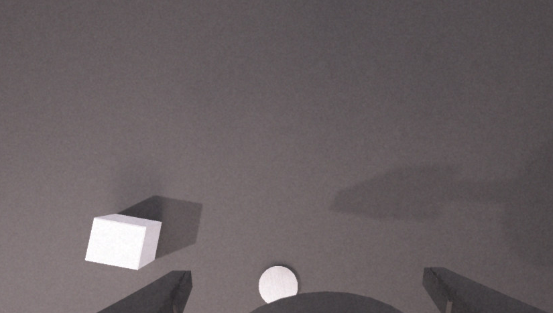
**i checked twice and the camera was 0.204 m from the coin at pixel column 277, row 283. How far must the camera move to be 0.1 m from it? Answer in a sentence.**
It works out to 0.104 m.

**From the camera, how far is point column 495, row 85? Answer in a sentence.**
That's 0.214 m.

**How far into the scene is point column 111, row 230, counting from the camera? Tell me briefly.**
0.187 m.

